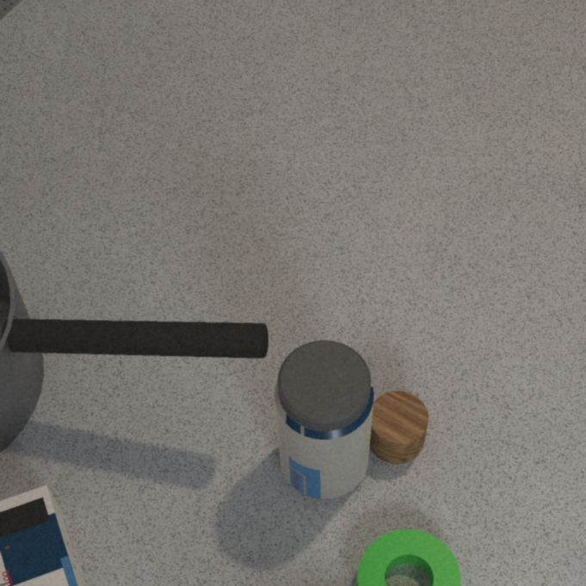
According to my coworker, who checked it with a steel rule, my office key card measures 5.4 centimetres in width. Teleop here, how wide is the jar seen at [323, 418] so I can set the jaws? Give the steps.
Depth ≈ 69.0 cm
Endpoints: (276, 419), (371, 419)
Span in pixels = 371 − 276 = 95 px
Focal length ≈ 1130 px
Physical span = depth × span in pixels / focal length = 69.0 × 95 / 1130 = 5.8 cm
